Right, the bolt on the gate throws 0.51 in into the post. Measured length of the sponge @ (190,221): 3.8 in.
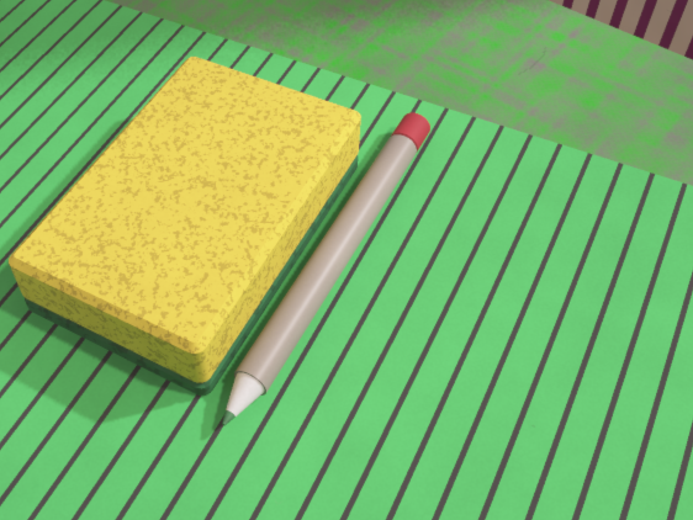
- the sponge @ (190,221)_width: 2.5 in
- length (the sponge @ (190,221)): 3.8 in
